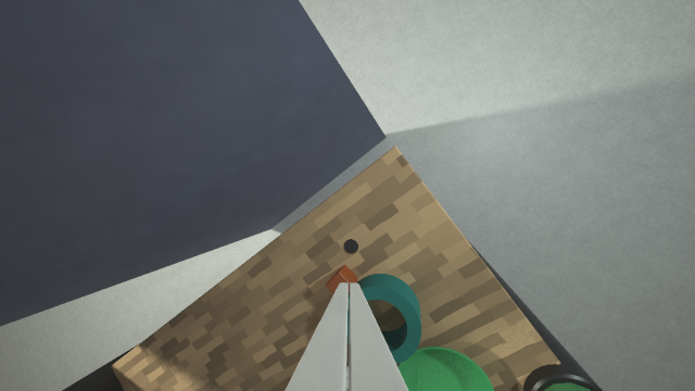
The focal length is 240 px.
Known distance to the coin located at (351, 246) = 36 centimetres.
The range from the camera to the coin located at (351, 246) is 36 centimetres.
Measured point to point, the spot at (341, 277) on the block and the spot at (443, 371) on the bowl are 19.4 centimetres apart.
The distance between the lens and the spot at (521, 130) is 98.4 centimetres.
